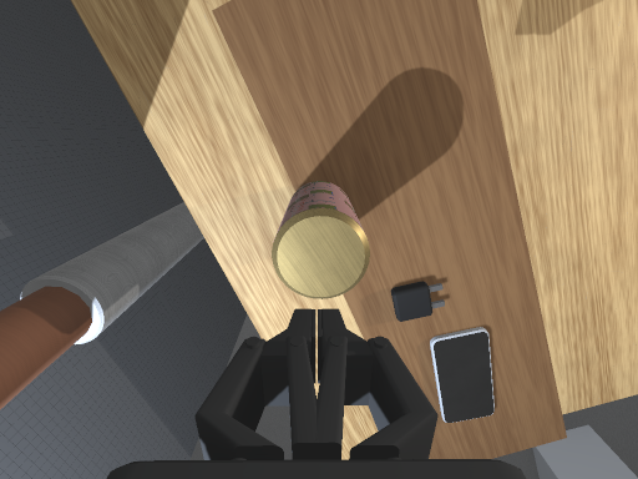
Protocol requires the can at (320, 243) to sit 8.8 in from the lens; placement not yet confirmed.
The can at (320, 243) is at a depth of 7.5 in.
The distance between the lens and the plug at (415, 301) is 12.8 in.
